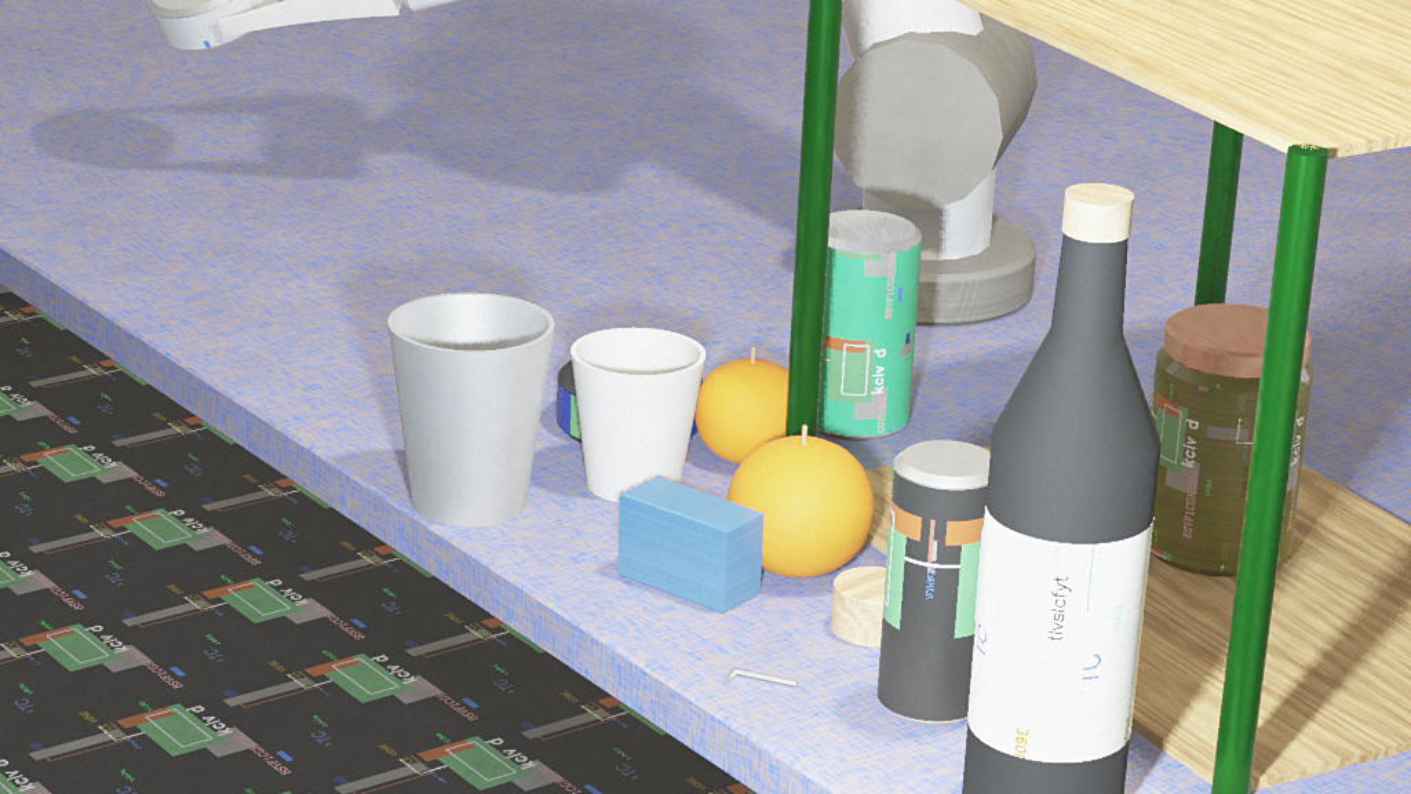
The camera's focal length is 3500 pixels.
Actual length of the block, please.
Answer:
Roughly 0.08 m.
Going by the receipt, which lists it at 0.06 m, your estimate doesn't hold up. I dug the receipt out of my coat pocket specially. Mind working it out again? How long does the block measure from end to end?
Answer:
0.06 m.
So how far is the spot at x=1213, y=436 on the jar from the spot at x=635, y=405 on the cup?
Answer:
Roughly 0.23 m.
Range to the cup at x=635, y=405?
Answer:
Roughly 1.44 m.
